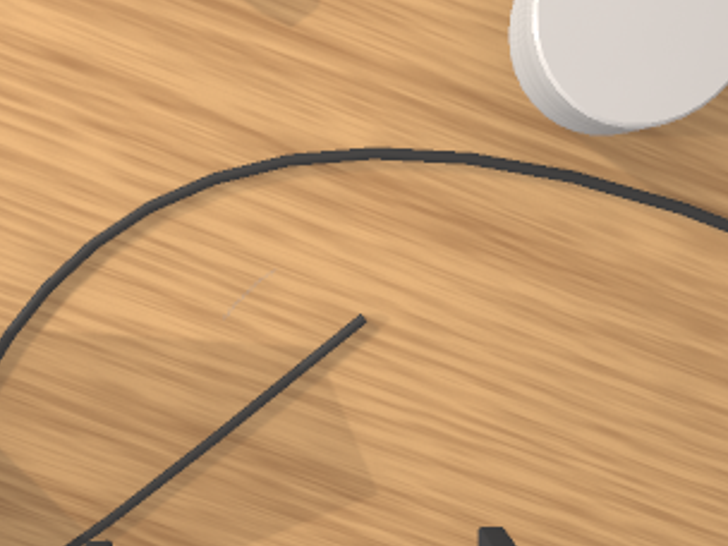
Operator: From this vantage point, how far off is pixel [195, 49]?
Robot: Approx. 20.3 cm
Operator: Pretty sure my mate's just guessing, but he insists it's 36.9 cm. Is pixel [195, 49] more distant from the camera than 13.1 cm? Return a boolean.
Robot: True
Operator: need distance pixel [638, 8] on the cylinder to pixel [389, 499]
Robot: Approx. 14.7 cm
